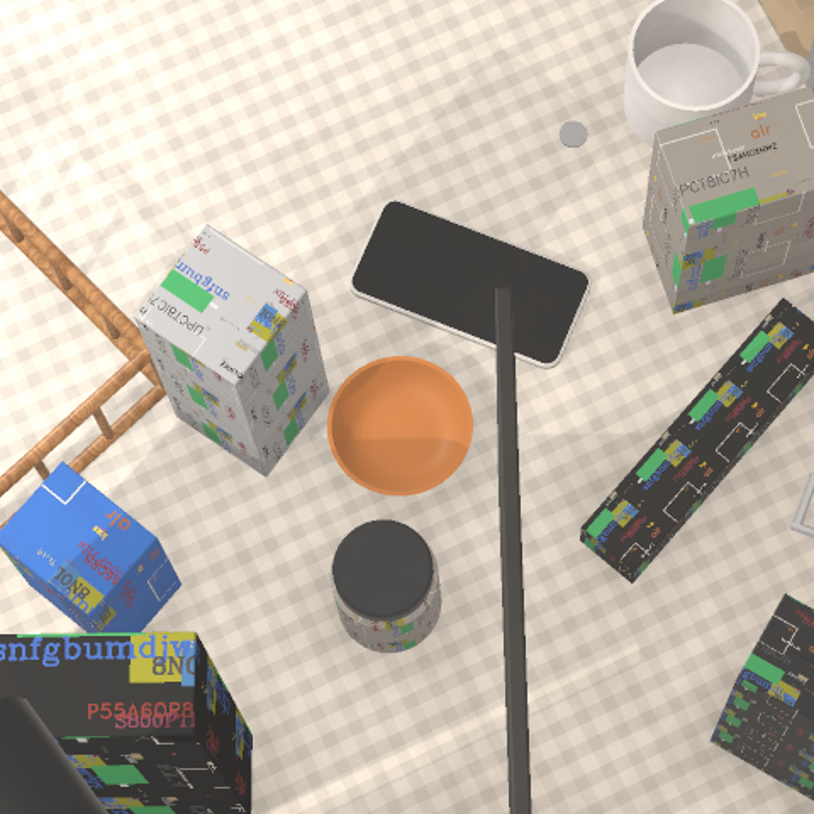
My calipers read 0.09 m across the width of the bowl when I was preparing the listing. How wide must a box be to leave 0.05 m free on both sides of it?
0.19 m
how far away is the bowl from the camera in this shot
about 1.66 m
